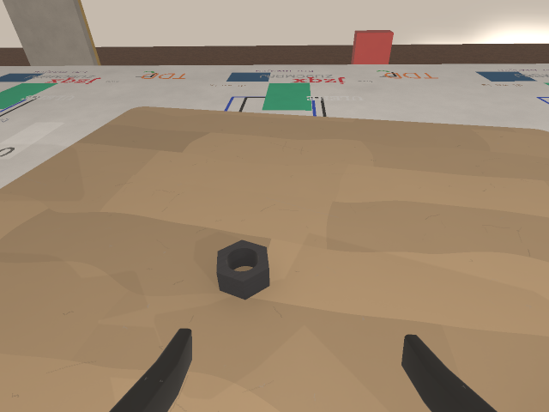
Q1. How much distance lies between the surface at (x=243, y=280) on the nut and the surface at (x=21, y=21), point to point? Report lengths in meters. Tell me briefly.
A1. approx 1.812 m

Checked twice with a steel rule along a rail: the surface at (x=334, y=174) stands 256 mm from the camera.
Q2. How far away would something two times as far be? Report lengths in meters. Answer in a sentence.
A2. That would be 0.512 m.

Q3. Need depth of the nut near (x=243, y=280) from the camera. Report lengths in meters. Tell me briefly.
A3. Depth: 0.153 m.

